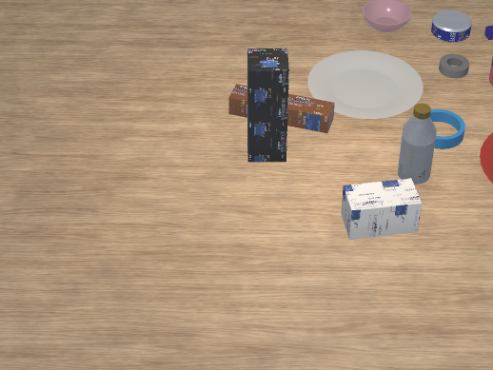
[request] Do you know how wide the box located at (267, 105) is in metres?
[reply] 0.07
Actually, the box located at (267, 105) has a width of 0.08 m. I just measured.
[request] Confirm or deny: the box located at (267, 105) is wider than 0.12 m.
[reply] No.
